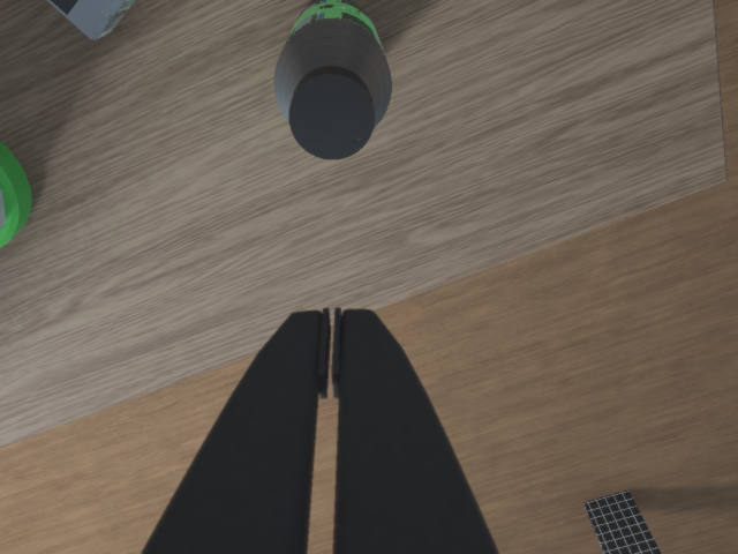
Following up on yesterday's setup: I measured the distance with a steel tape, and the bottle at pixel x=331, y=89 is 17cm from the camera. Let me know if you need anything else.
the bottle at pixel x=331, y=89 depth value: 17cm
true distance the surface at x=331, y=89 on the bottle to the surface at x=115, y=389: 32cm
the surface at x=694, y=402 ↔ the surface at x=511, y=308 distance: 52.2cm
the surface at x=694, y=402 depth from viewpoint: 125.1cm
